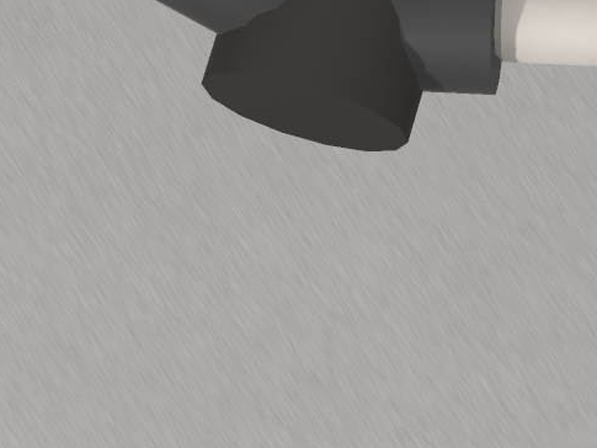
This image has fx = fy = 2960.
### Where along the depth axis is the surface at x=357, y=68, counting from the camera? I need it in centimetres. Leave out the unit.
123

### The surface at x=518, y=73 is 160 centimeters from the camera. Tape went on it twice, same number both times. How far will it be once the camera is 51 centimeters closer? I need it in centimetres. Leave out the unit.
109

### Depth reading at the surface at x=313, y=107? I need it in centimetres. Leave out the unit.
126

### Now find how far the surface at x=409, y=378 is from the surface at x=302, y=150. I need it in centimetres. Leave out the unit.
14

